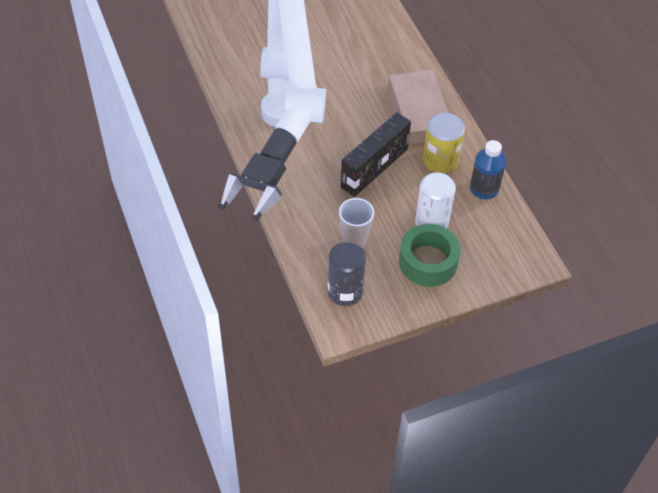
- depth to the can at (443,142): 2.1 meters.
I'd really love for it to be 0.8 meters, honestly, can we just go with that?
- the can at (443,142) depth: 2.1 meters.
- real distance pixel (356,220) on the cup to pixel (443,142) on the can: 0.2 meters.
